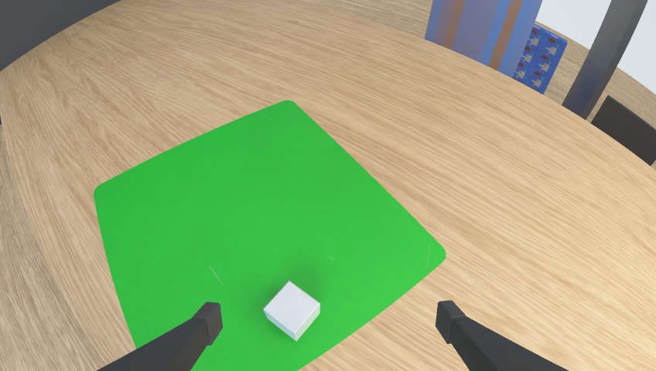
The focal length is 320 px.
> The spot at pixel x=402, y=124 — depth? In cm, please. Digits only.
41
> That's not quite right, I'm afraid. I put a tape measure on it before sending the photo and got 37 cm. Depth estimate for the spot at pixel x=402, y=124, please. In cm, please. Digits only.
37
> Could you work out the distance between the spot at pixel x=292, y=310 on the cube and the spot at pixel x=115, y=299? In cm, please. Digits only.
16
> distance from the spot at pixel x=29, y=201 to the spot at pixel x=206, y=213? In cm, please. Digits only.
25
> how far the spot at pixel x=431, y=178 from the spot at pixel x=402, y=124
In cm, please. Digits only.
9
